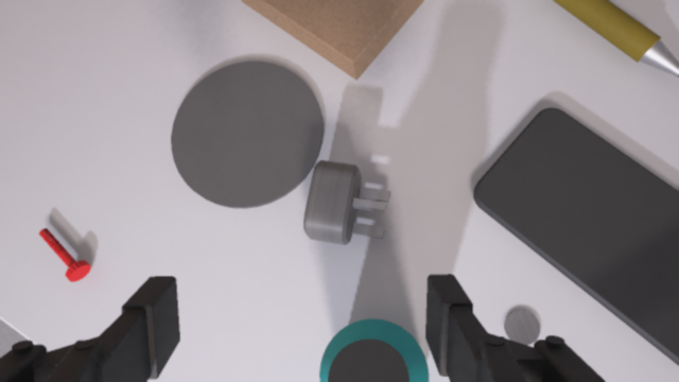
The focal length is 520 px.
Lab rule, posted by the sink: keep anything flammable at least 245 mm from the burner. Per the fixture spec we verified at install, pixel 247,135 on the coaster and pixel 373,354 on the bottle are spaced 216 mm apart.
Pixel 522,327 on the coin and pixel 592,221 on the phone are 82 mm apart.
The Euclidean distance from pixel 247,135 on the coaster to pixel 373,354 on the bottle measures 216 mm.
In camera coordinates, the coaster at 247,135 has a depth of 387 mm.
